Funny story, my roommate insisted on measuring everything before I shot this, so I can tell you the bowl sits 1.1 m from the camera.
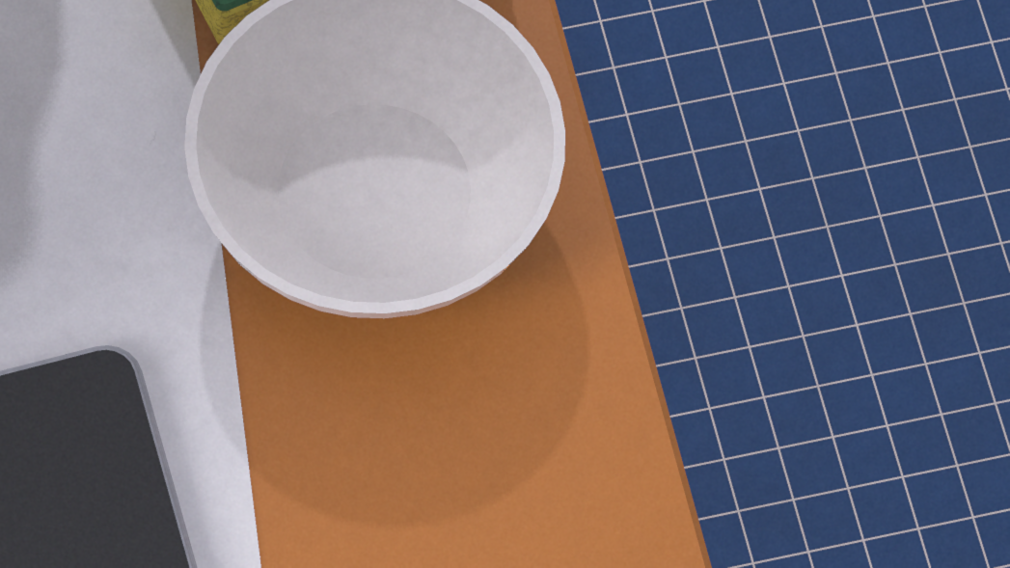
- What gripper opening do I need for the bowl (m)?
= 0.102
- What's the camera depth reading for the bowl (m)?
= 1.1
